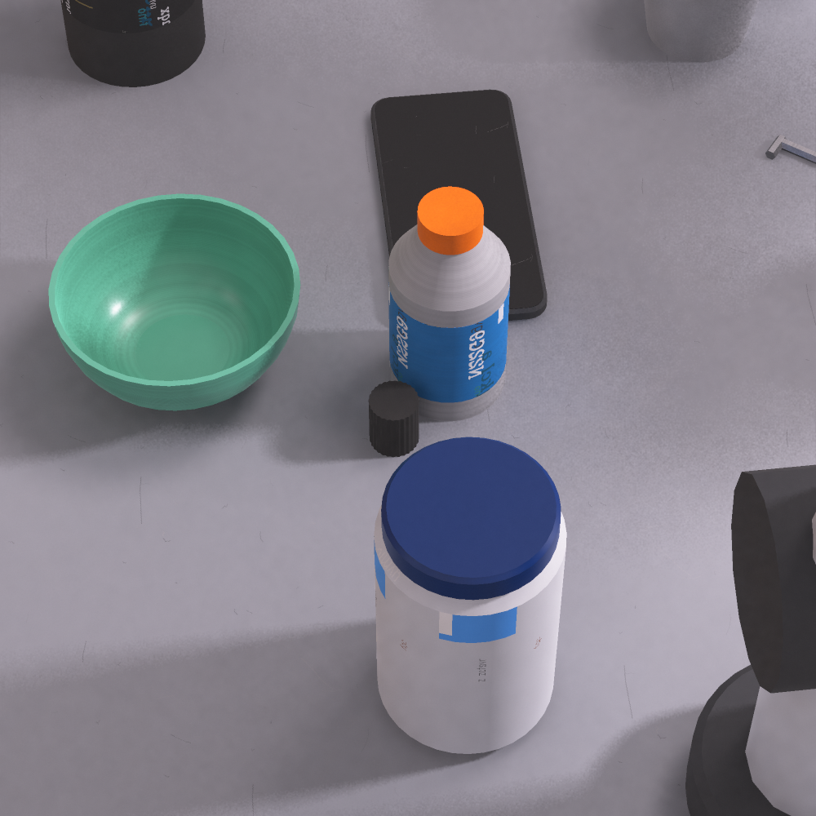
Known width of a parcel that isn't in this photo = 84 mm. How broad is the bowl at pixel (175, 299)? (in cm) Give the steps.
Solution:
Depth ≈ 112.6 cm
Edge pixels: (49, 301), (298, 301)
Apparent size = 298 - 49 = 249 px
Focal length ≈ 2370 px
Real size = depth * apparent size / focal length = 112.6 * 249 / 2370 = 11.8 cm
